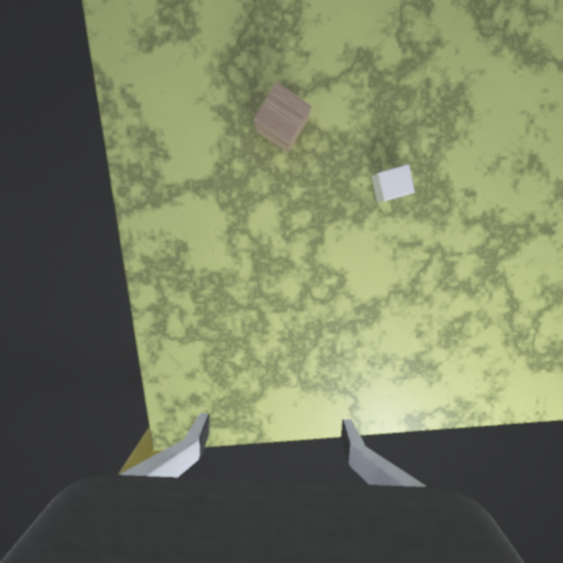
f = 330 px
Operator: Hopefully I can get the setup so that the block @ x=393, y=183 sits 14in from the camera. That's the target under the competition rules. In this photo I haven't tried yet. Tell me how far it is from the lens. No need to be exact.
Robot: 13in
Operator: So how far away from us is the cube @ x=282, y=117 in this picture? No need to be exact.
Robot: 12in
